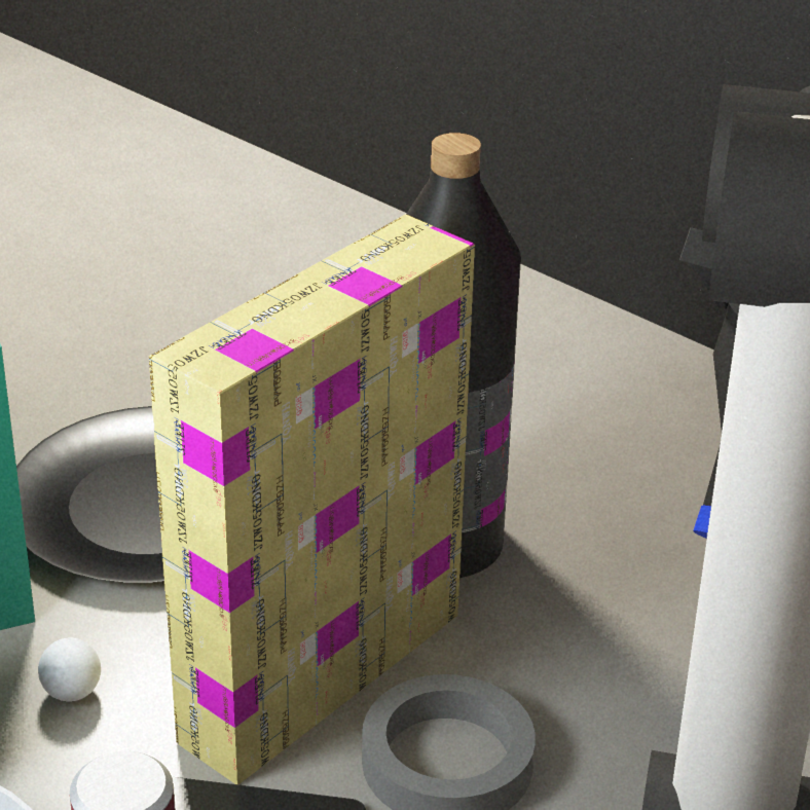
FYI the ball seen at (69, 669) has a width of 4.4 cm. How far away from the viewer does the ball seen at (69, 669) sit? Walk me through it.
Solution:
Real size ≈ 4.4 cm (given)
Opposite edges: (38, 669), (101, 669)
Size in the image = 101 − 38 = 63 px
Focal length ≈ 1890 px
Distance = focal length × real size / size in the image = 1890 × 4.4 / 63 = 132.0 cm
